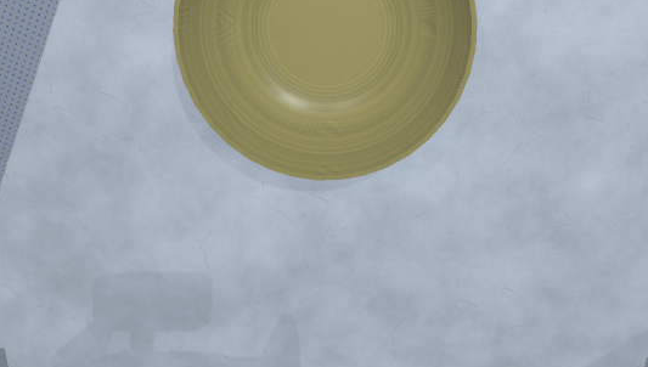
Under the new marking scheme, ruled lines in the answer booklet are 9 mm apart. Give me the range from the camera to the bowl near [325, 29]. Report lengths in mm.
409
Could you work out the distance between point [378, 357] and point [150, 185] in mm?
228
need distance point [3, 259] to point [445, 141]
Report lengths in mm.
355
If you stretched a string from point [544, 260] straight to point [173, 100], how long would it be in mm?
295
